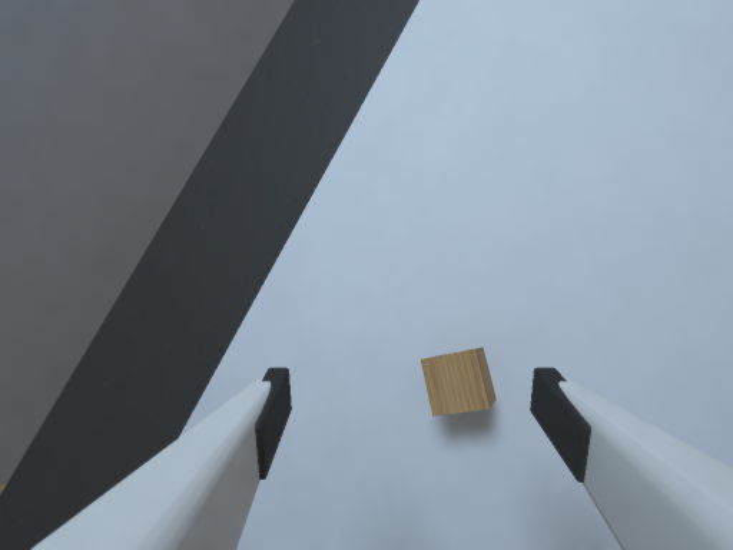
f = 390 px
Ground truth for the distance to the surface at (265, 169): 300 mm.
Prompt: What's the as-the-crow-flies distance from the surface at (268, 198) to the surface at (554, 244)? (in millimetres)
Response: 200

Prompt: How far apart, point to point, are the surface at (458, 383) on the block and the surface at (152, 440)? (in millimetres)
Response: 261

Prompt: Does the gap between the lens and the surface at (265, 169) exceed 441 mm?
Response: No.

